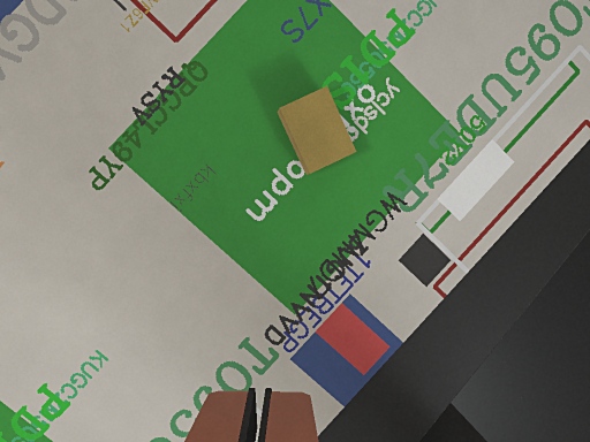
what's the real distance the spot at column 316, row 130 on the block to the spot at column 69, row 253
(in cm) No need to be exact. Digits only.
16
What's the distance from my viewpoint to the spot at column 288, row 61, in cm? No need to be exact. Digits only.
28
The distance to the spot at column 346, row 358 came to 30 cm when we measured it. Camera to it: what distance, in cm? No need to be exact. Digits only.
30
